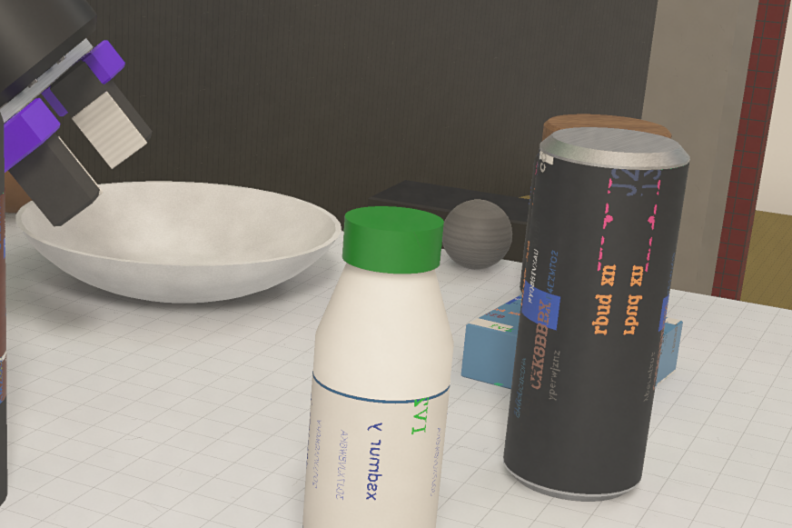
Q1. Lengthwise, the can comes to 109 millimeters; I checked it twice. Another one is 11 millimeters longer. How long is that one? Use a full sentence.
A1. It works out to 120 millimeters.

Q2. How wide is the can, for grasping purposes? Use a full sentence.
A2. Measured across, the can comes to 41 millimeters.

